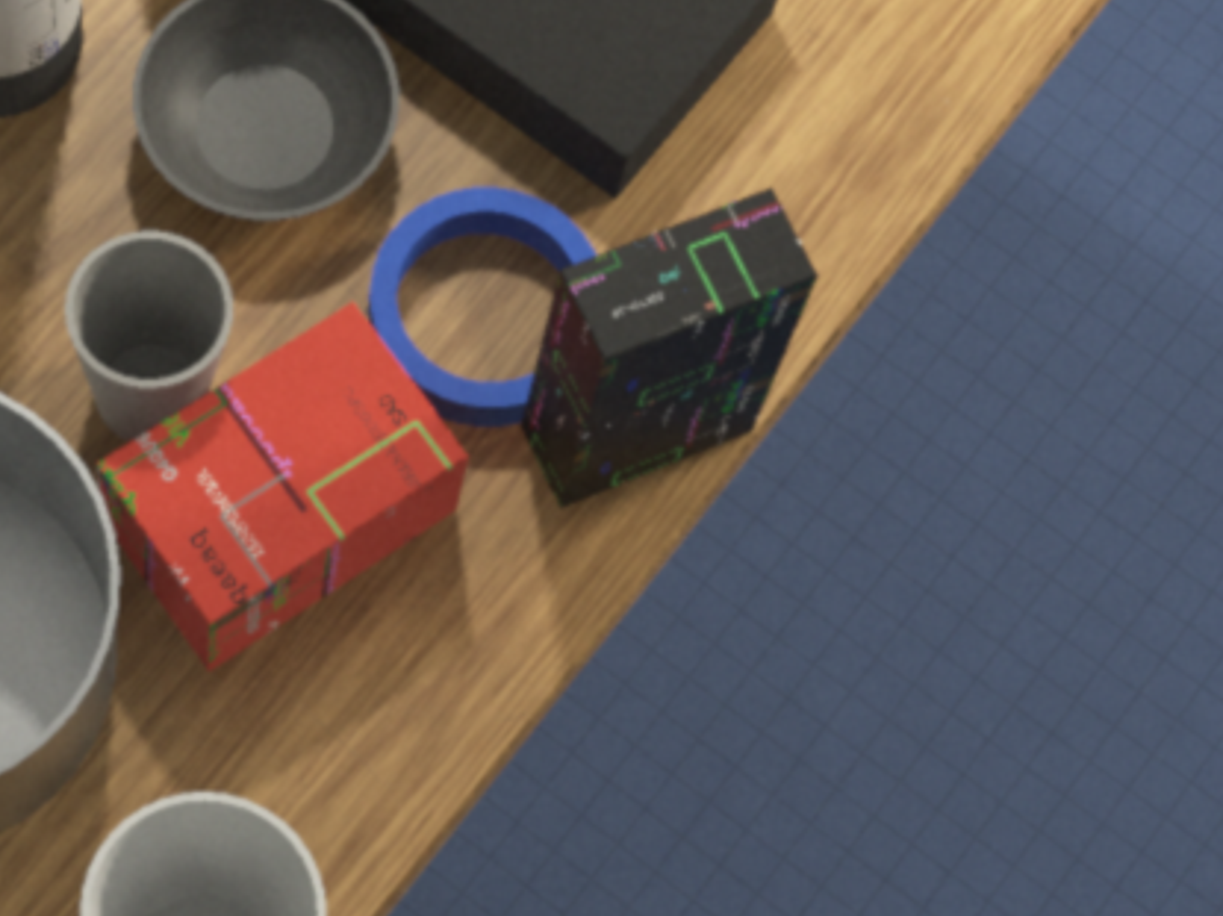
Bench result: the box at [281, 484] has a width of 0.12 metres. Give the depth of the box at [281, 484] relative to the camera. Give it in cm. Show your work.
Physical size = 12.0 cm, as given
Opposite edges: (142, 574), (419, 393)
Size in pixels = √((419 − 142)² + (574 − 393)²) = 331 px
Focal length ≈ 3630 px
Distance = focal length × physical size ÷ size in pixels = 3630 × 12.0 ÷ 331 = 131.6 cm
